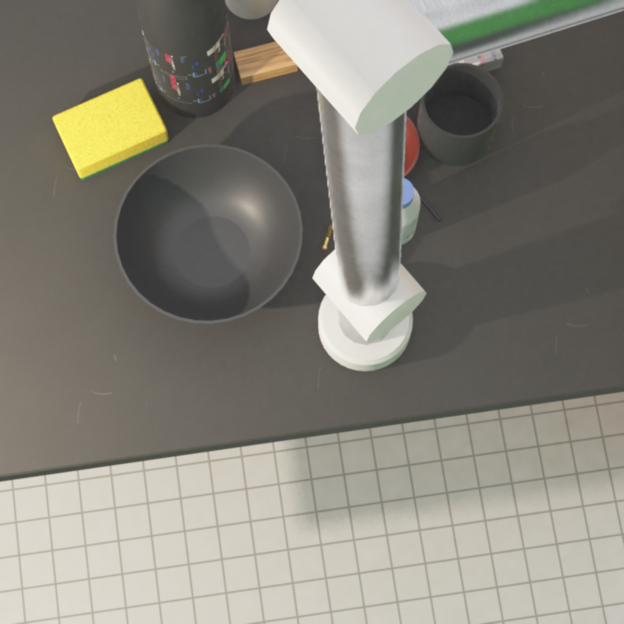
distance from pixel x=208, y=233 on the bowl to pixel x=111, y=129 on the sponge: 154 mm
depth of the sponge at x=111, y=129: 1604 mm
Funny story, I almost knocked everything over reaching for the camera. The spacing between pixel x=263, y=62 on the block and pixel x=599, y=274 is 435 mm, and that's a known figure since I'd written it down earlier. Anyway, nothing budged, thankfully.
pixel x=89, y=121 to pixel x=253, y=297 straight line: 266 mm
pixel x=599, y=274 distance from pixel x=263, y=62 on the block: 435 mm
